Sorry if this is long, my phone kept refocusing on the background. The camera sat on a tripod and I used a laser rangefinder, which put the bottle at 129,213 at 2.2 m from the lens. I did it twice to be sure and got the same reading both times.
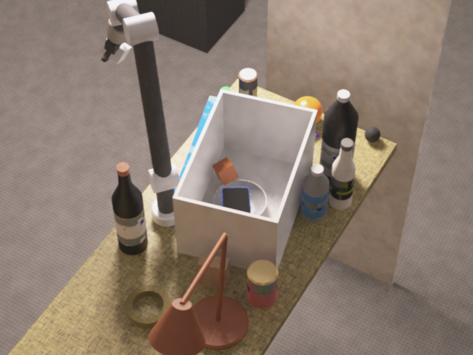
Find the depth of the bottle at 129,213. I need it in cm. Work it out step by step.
Depth = 220.0 cm (your figure)
There's nothing to calculate: the depth is 220.0 cm.
